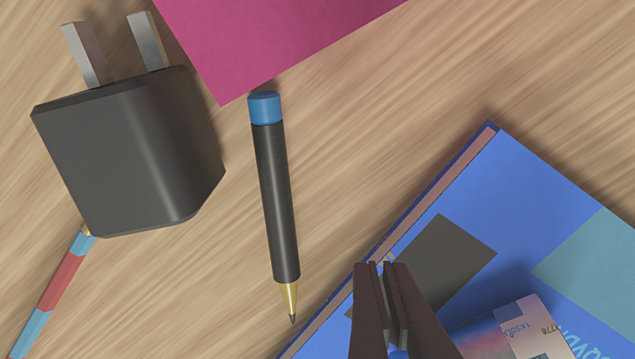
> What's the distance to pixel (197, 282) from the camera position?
184 mm
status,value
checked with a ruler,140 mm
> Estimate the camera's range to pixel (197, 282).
140 mm
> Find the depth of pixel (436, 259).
118 mm
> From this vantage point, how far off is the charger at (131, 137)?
85 mm
